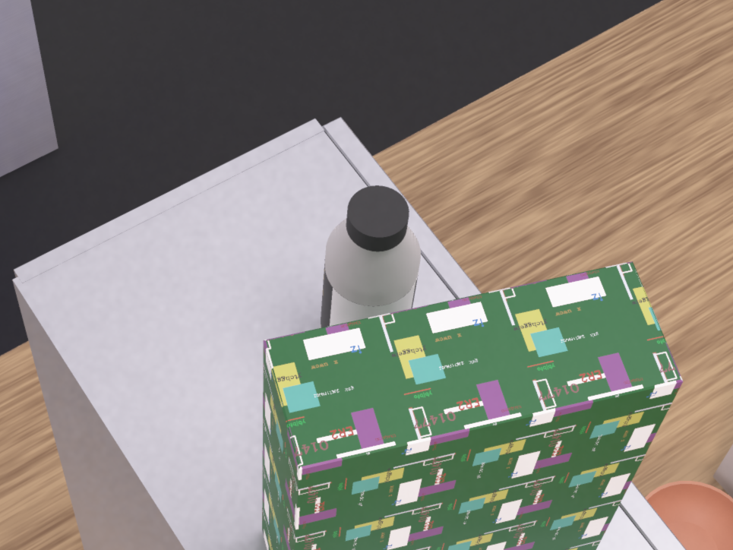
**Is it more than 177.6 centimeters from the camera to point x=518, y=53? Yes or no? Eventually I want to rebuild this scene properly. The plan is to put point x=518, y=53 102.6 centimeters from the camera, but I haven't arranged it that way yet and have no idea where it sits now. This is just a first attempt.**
Yes.

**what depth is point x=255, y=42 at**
264.4 centimeters.

